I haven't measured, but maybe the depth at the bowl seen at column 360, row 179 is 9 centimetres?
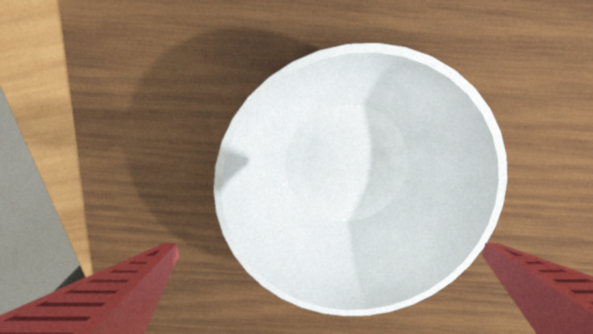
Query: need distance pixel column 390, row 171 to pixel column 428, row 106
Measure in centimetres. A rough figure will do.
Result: About 4 centimetres, straight-line.
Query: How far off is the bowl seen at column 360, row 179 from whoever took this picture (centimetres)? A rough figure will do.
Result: 19 centimetres from the camera.
